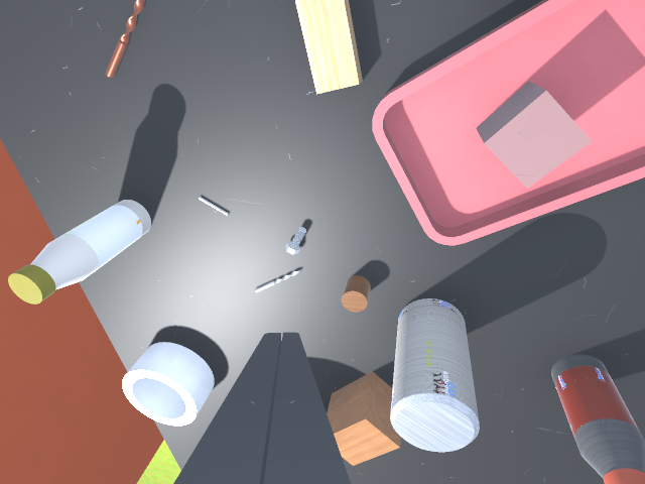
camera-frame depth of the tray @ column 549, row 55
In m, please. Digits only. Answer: 0.256
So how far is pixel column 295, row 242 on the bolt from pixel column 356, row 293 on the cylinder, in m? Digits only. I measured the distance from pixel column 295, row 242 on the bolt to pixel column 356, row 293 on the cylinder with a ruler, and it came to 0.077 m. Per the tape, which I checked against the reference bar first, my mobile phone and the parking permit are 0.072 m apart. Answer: 0.077
